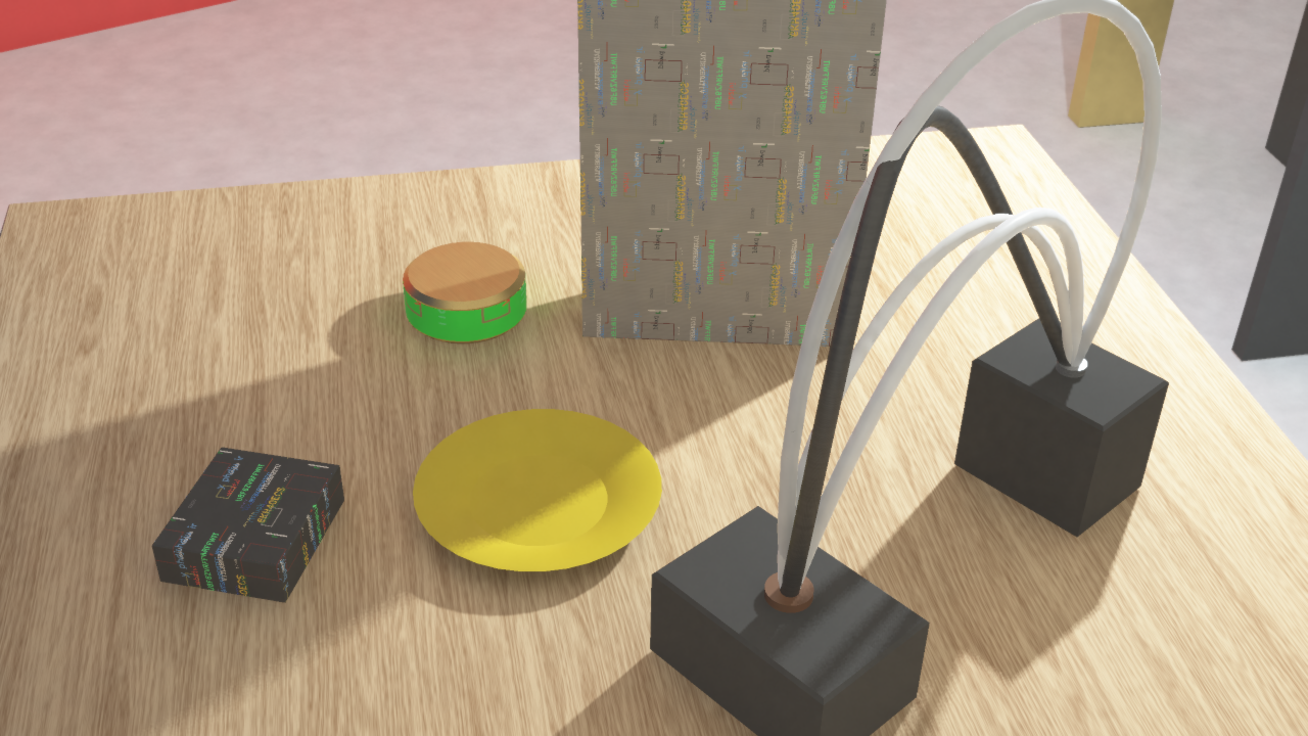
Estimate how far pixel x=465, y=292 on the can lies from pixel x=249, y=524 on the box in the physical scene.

24.8 cm

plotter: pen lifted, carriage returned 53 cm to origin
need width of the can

8.3 cm

